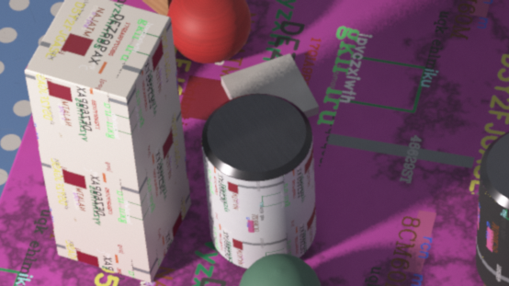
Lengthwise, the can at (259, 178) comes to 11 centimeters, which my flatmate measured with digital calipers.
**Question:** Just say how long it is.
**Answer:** It's 11 centimeters long.

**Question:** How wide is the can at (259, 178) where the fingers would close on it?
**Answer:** 7 centimeters wide.

